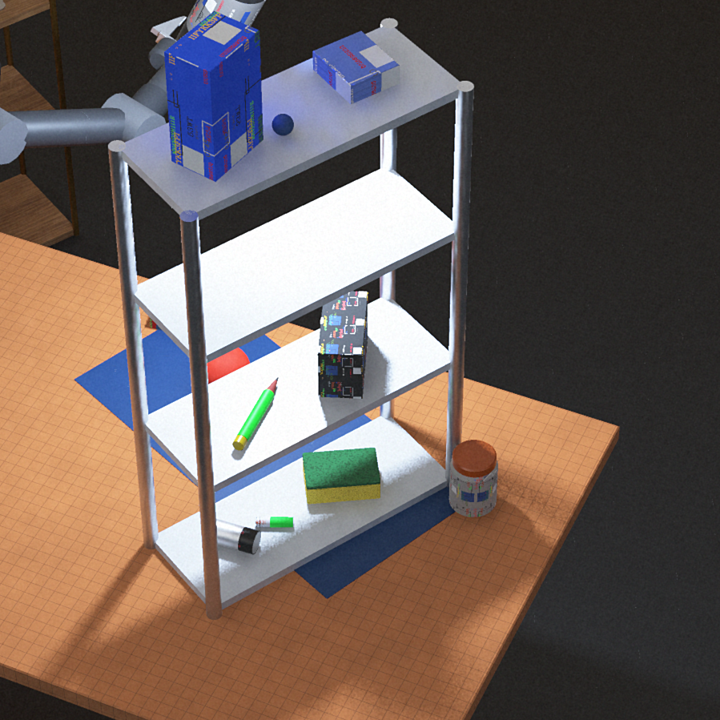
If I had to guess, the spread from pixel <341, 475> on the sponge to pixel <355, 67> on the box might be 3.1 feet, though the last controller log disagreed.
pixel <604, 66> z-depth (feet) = 17.3
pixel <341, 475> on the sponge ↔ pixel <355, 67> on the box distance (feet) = 2.2
